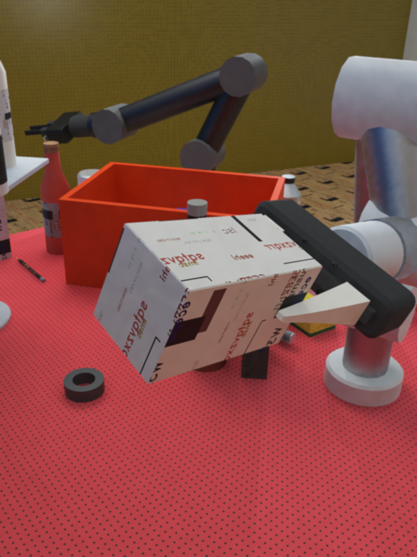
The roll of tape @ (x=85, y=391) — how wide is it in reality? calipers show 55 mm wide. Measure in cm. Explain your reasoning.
Physical size = 5.5 cm (given)
There's nothing to calculate: the width is 5.5 cm.
